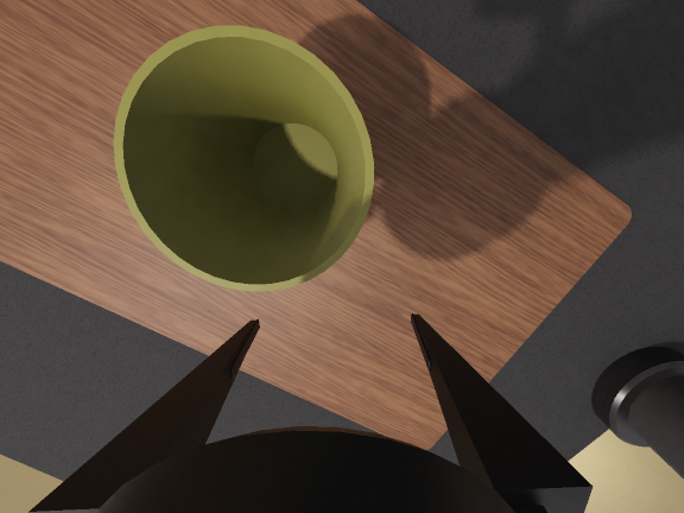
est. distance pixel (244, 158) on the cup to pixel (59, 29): 127 mm
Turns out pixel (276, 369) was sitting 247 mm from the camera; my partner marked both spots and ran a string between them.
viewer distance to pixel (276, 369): 247 mm
